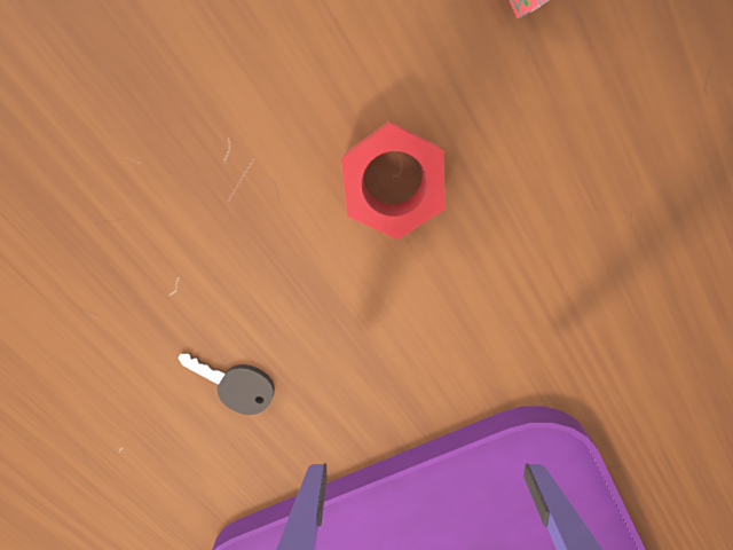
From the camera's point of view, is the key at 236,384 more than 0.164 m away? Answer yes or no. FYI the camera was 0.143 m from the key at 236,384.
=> no
